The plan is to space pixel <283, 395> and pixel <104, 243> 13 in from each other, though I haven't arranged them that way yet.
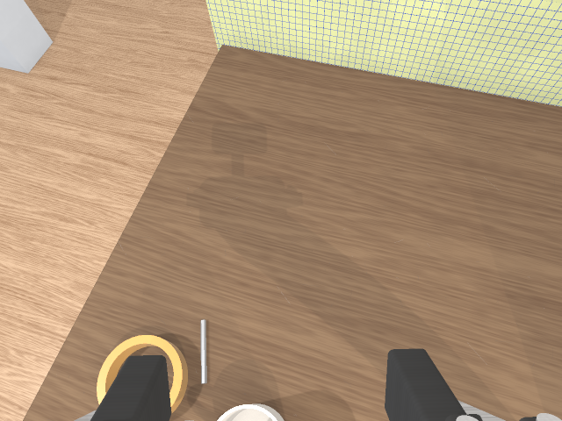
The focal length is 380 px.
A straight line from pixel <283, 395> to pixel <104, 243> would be 44 in long.
